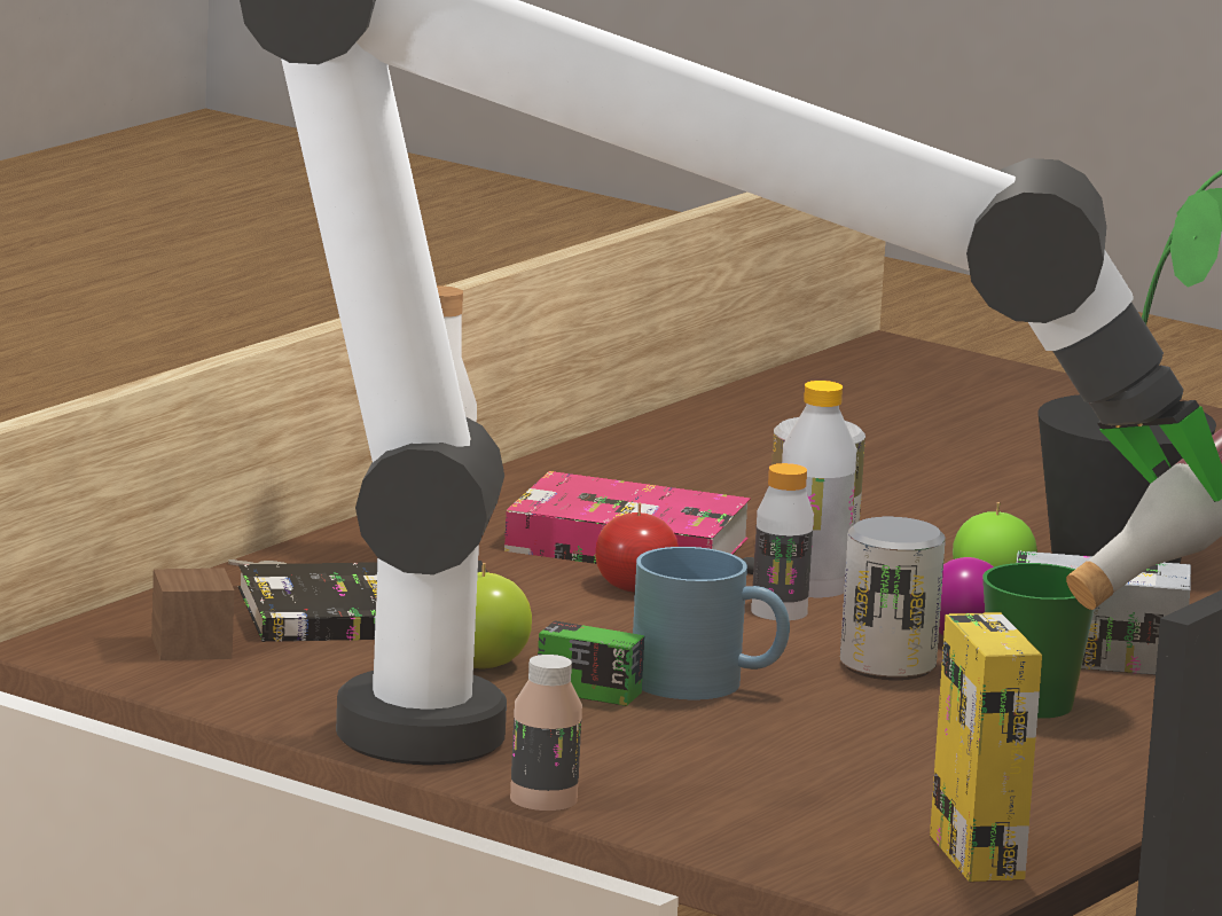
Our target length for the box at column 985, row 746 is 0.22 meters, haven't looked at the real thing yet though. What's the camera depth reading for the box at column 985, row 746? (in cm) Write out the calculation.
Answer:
Real span ≈ 18.7 cm
Opposite edges: (976, 881), (995, 612)
Span in pixels = √((995 - 976)² + (881 - 612)²) = 270 px
Focal length ≈ 5560 px
Depth = focal length · real span / span in pixels = 5560 · 18.7 / 270 = 385.1 cm
